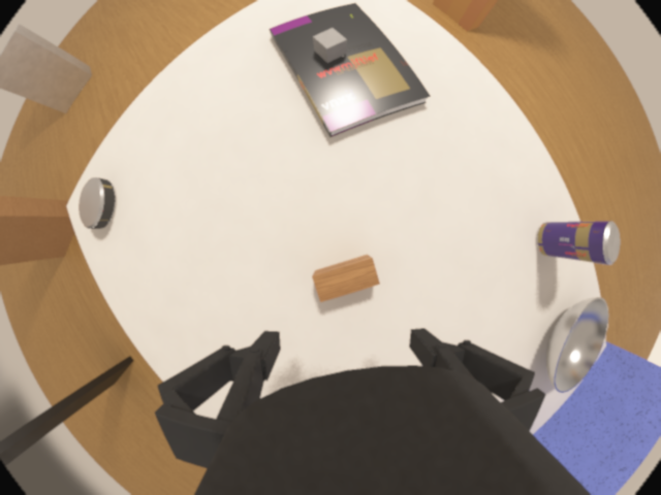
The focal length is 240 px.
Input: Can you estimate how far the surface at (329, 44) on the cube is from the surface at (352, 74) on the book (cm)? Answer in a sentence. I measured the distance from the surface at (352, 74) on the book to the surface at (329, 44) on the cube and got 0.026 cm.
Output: That 0.026 cm doesn't fit this picture. I'd estimate 4.9 cm.
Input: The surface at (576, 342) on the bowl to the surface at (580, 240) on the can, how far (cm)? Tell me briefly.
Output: Somewhere around 27.9 cm.
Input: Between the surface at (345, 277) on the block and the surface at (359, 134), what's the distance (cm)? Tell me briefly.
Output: About 17.3 cm.
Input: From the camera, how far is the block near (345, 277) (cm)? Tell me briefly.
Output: About 24.5 cm.
